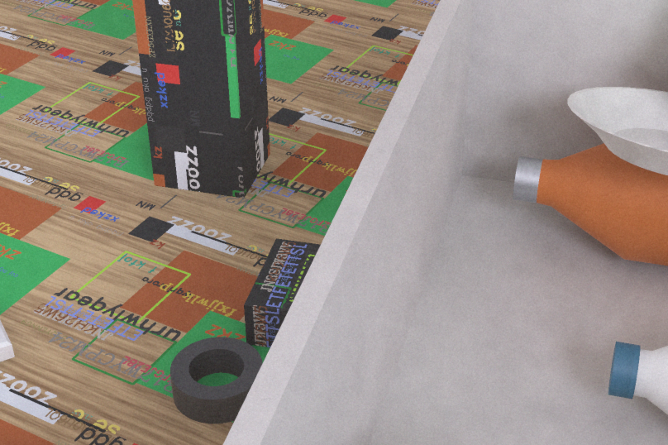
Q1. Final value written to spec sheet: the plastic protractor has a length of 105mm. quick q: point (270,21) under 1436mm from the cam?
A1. Yes.

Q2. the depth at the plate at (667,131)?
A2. 708mm.

